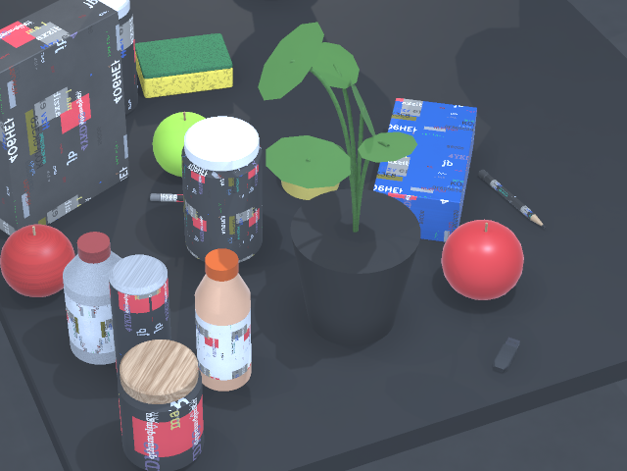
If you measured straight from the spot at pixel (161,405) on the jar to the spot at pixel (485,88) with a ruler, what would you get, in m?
0.69 metres.

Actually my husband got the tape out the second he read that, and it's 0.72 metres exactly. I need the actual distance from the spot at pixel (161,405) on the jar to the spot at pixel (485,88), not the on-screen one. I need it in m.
0.72 metres.

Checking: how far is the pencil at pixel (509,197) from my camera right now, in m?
1.81 metres.

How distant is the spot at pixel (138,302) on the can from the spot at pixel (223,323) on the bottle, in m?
0.09 metres.

